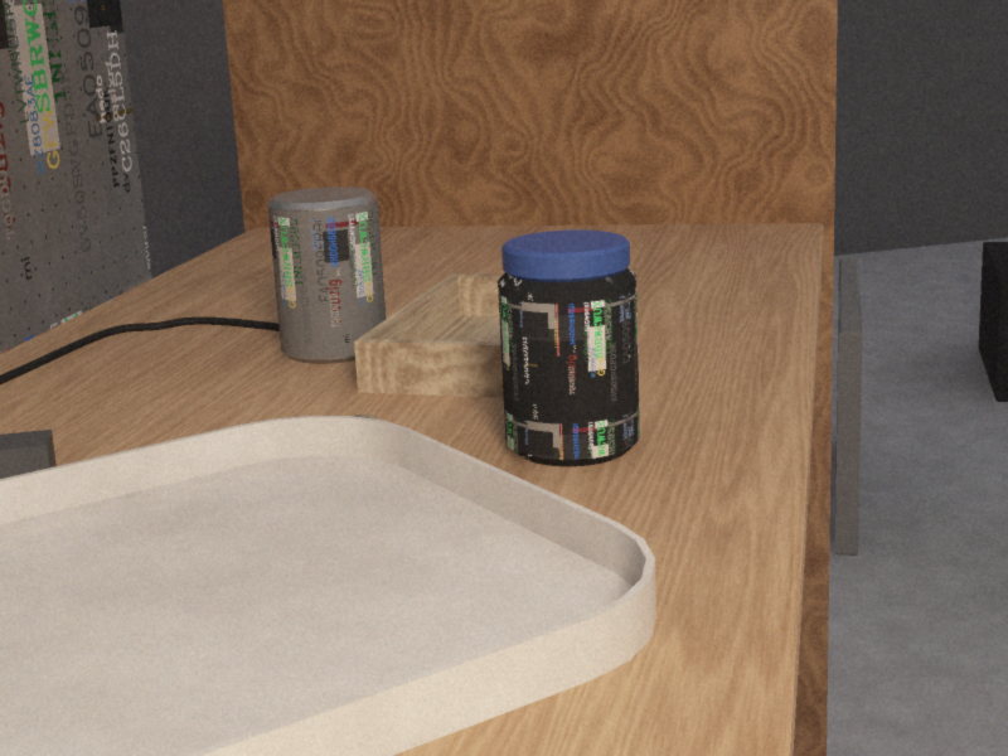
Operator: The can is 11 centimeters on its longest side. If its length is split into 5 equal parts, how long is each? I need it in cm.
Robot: 2.2 cm
